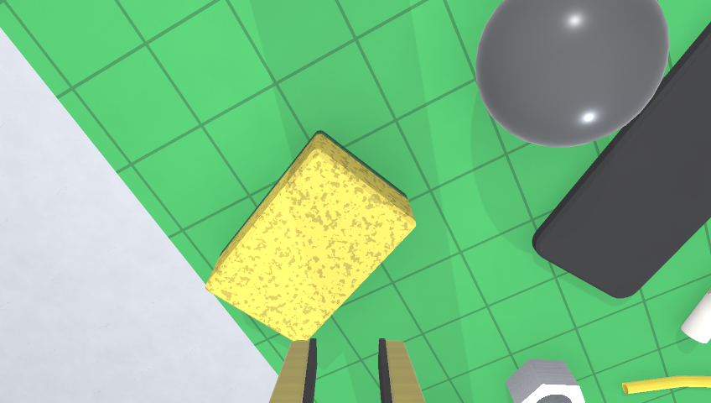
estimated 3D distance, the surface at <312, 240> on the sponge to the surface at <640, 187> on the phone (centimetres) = 17
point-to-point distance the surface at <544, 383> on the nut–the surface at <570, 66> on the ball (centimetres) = 19
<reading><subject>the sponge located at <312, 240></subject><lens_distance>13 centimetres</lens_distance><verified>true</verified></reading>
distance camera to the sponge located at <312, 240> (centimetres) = 13
